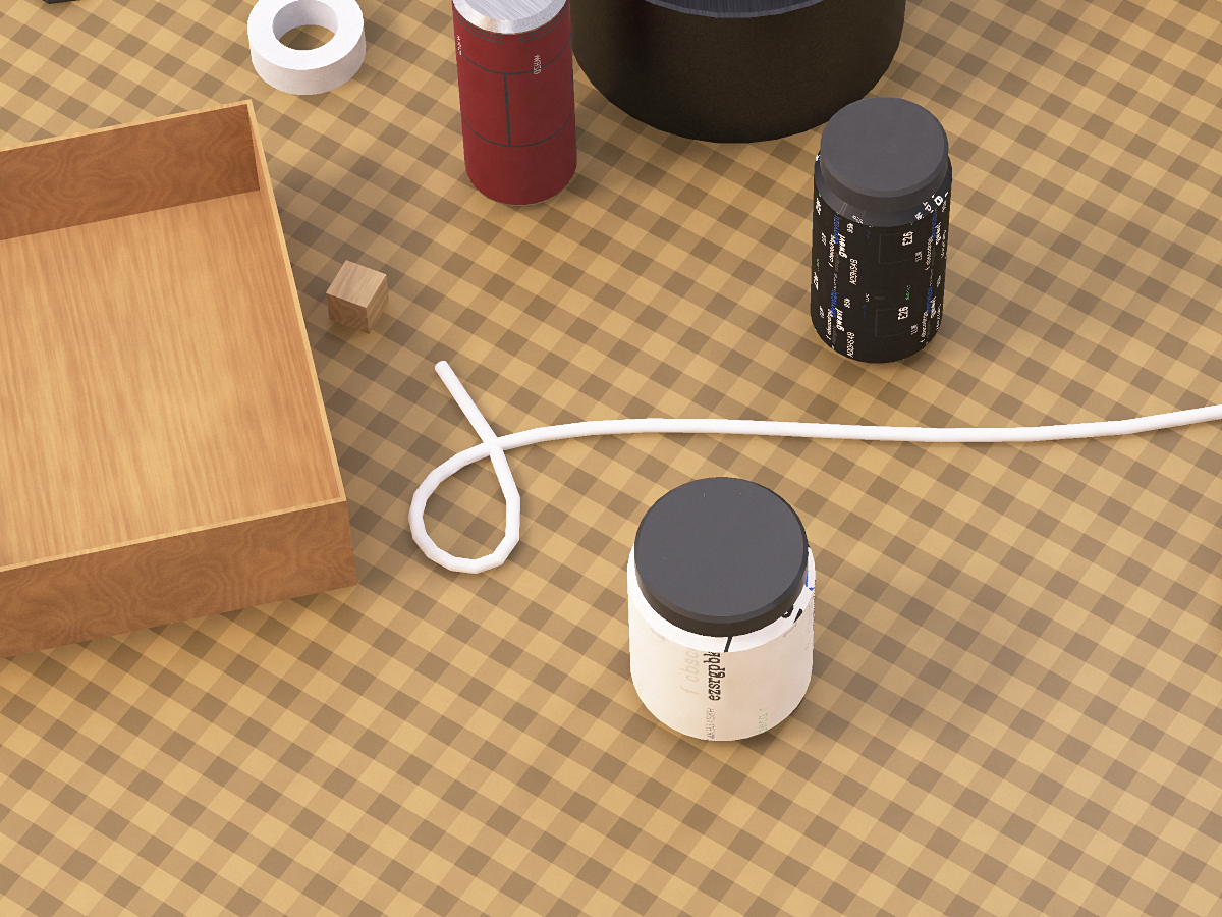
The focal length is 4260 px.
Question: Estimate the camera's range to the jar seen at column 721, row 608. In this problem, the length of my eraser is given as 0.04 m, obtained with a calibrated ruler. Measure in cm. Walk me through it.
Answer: Real span: about 11.7 cm
Opposite edges: (721, 477), (721, 740)
Span in the image = 740 - 477 = 263 px
Depth = focal length * real span / span in the image = 4260 * 11.7 / 263 = 189.5 cm
